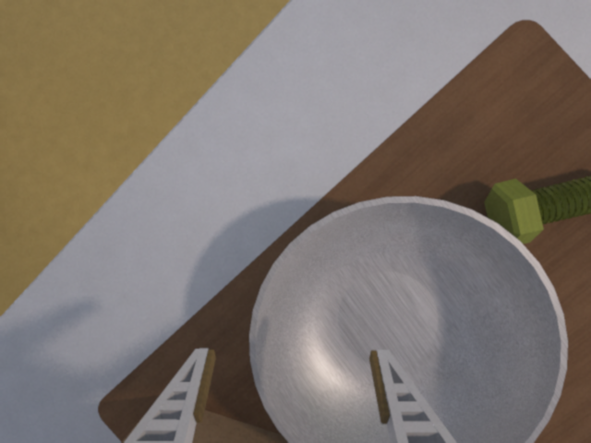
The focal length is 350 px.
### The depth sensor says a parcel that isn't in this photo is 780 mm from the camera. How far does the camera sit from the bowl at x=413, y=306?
~213 mm.

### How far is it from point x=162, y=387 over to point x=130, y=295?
~66 mm.

